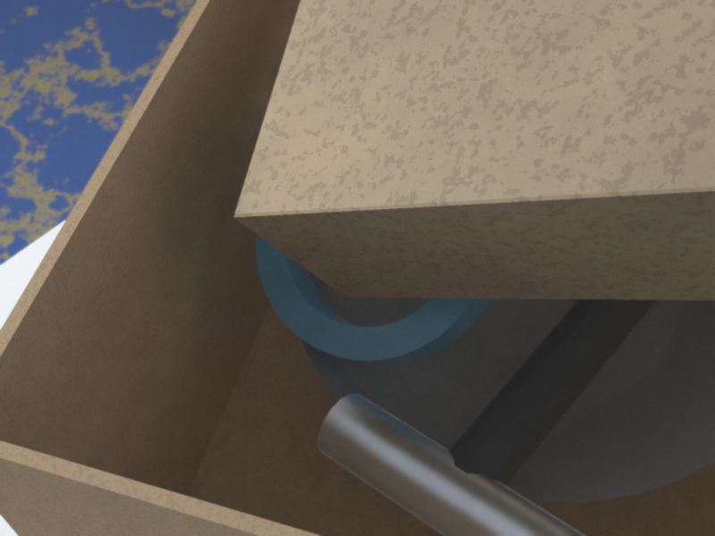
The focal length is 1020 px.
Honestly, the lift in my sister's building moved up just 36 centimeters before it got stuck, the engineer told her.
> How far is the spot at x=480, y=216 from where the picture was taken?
29.4 centimeters
